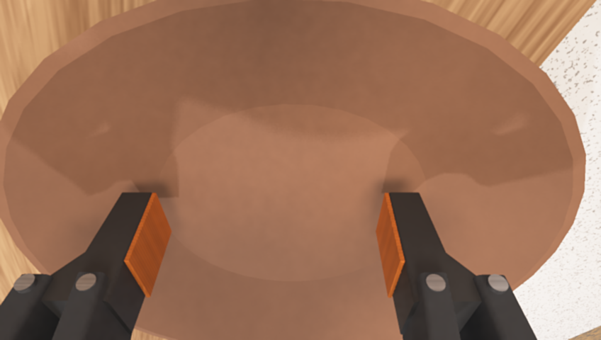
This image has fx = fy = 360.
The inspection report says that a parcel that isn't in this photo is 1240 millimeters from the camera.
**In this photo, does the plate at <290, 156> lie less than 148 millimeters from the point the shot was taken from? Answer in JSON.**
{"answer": true}

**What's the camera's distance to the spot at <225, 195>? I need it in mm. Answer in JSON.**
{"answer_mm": 129}

